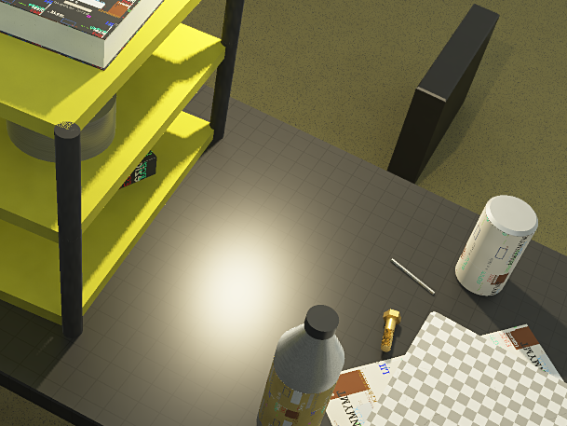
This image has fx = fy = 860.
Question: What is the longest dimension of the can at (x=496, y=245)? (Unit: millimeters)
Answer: 131mm

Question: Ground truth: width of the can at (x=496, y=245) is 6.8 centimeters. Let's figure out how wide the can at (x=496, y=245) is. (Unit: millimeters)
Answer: 68mm

